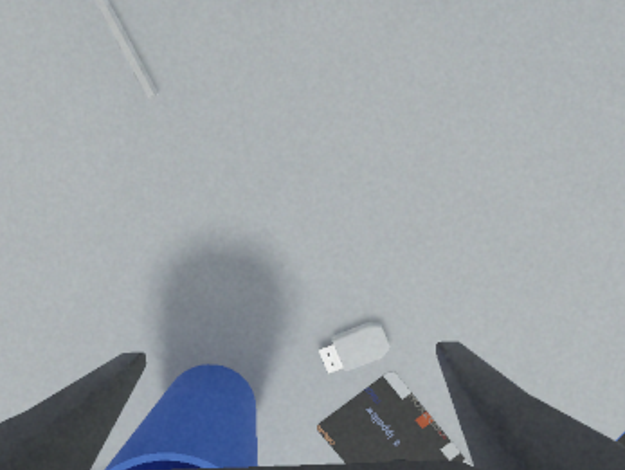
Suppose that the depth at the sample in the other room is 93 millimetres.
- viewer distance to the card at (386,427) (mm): 353
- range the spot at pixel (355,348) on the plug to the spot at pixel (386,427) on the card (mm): 52
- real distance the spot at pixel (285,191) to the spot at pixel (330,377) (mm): 105
